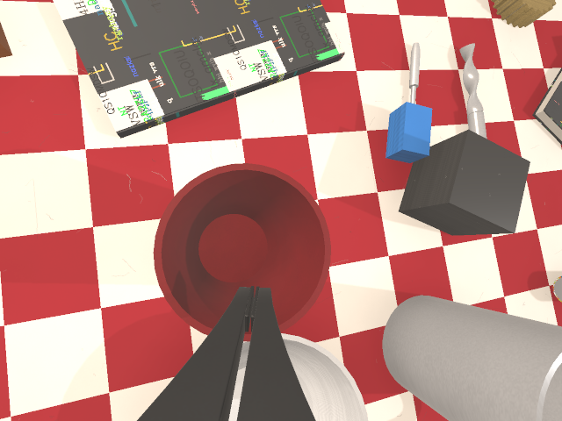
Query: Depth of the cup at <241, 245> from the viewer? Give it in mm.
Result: Roughly 211 mm.
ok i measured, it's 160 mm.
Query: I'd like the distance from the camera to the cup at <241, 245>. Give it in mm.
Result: 160 mm.
